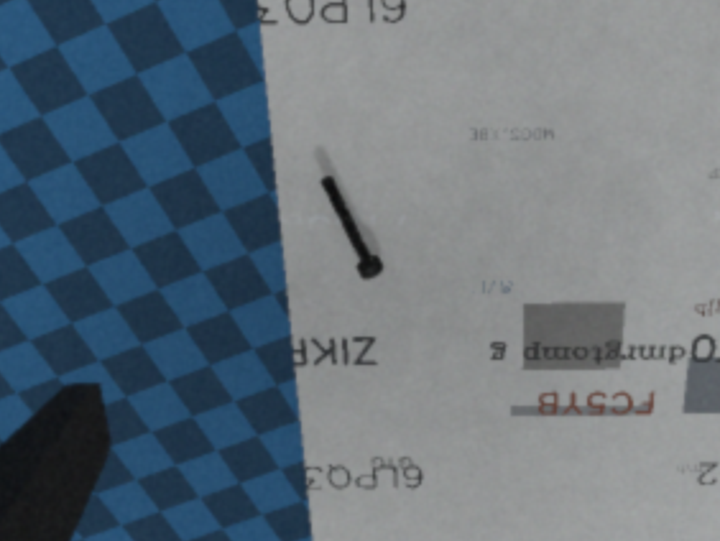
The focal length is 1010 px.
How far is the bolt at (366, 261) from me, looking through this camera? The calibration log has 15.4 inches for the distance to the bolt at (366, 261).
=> 15.4 inches
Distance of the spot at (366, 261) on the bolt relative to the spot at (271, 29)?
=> roughly 3.7 inches
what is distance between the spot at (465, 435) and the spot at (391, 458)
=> roughly 1.4 inches
